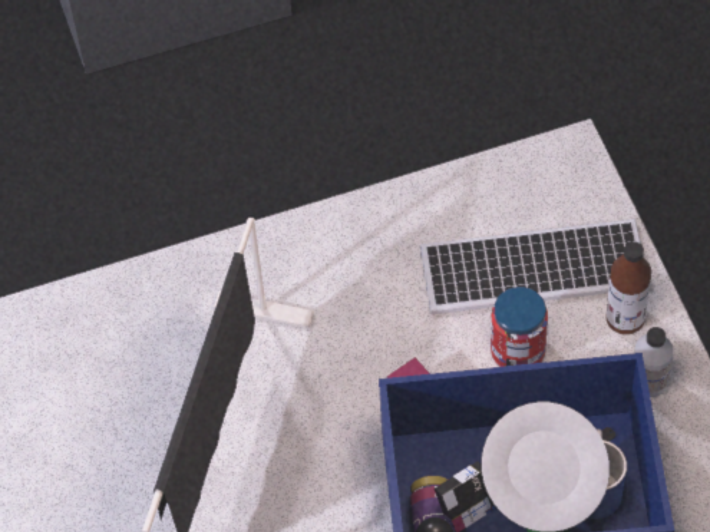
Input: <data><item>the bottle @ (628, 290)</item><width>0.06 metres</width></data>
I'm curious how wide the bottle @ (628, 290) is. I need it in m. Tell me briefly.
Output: 0.06 metres wide.
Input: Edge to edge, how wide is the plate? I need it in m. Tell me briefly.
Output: 0.19 metres wide.
